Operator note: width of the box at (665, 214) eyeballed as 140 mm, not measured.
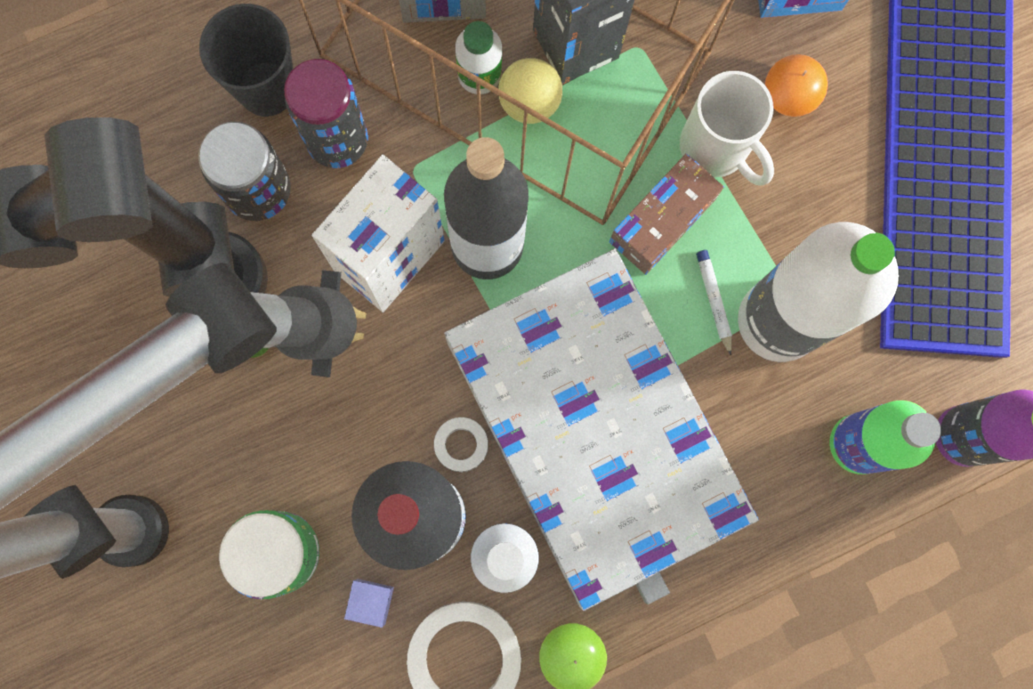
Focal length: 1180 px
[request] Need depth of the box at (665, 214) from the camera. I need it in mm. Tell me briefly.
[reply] 1192 mm.
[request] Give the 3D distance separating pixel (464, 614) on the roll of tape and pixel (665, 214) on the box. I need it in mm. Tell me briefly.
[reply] Somewhere around 445 mm.
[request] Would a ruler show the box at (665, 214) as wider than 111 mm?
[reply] No
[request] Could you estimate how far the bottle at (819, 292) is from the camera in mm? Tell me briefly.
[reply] Approximately 979 mm.
